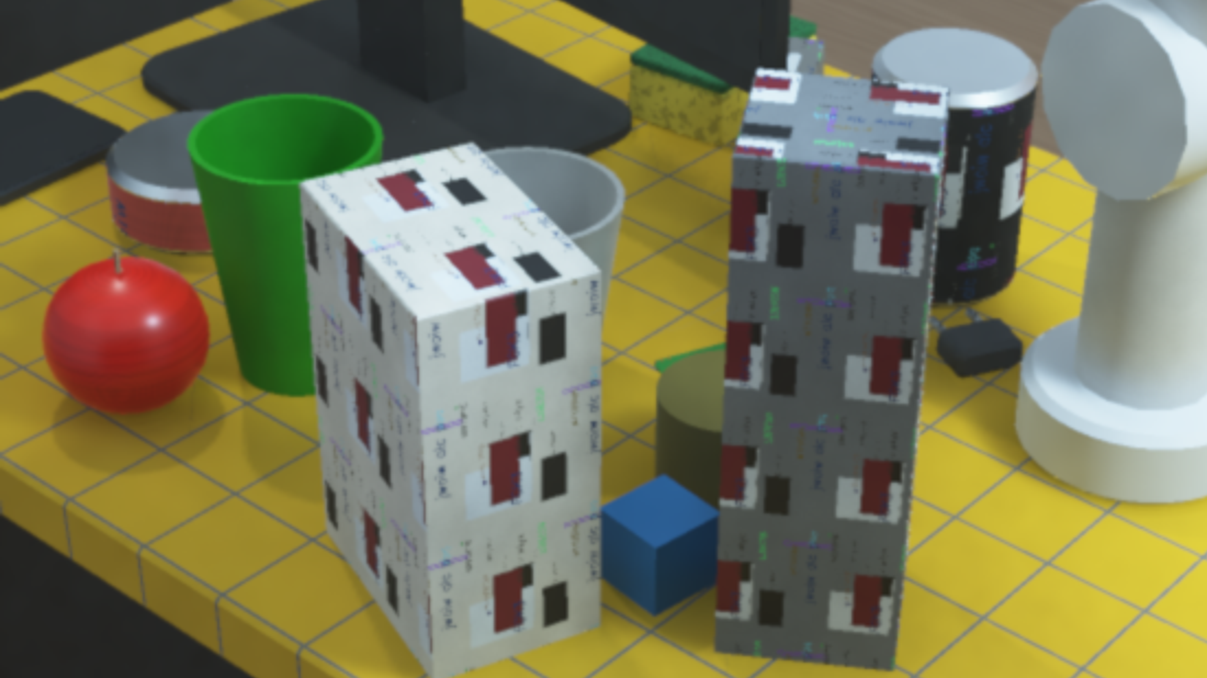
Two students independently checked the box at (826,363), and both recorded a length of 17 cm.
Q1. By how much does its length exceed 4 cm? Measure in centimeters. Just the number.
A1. 13

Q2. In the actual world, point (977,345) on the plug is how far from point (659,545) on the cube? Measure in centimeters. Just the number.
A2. 16.9

